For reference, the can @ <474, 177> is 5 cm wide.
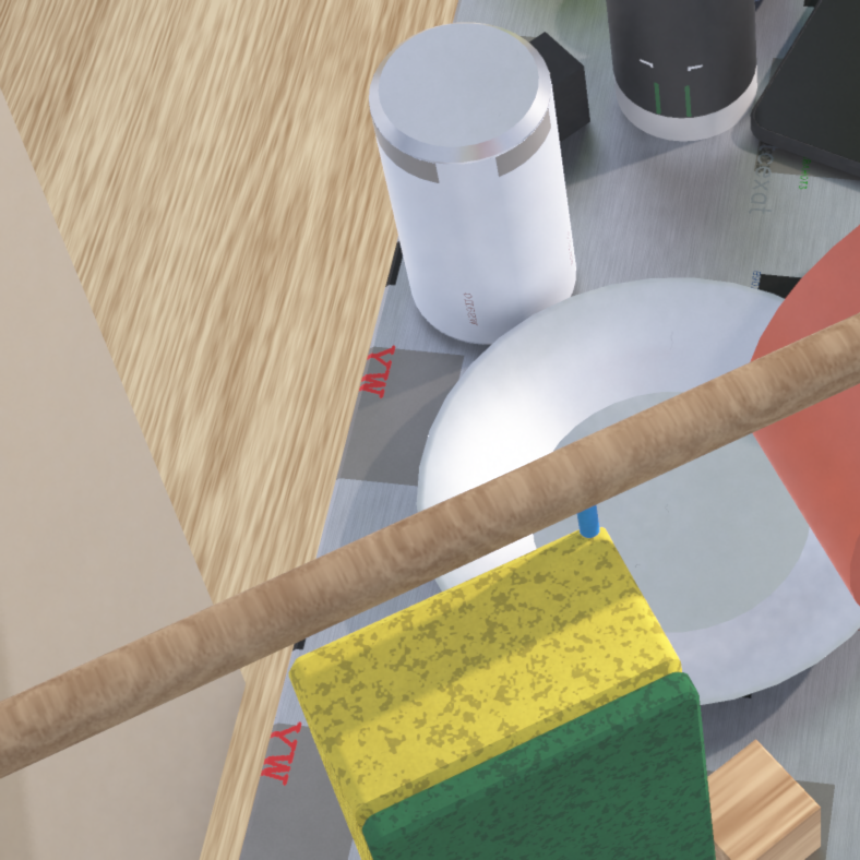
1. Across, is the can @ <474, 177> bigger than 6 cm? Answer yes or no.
no
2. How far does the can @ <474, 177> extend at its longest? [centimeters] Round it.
10 cm
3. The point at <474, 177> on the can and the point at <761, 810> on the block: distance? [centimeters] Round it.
19 cm
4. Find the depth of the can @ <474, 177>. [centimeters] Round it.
72 cm
